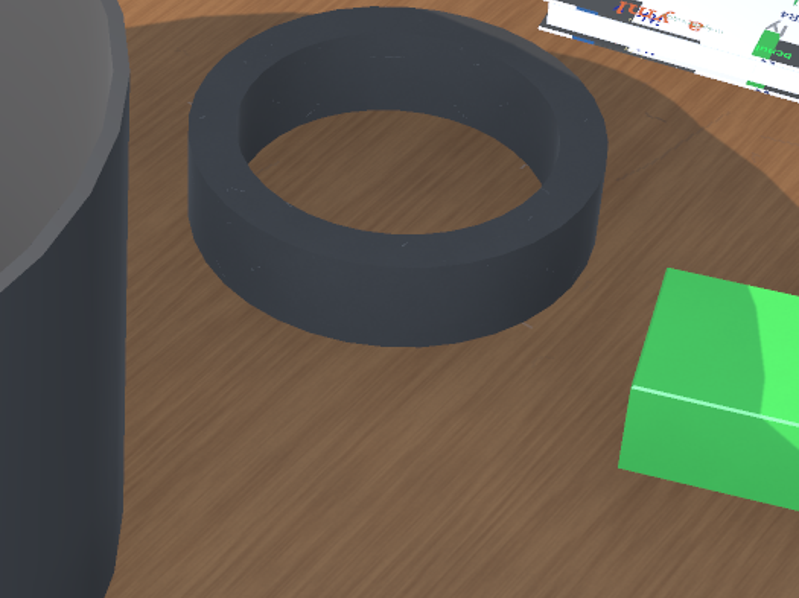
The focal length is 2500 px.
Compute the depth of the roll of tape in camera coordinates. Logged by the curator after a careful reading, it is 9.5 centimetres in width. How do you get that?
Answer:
Physical span = 9.5 cm (as stated)
Edges: (189, 176), (603, 176)
Span in the image = 603 - 189 = 414 px
Depth = focal length * physical span / span in the image = 2500 * 9.5 / 414 = 57.4 cm
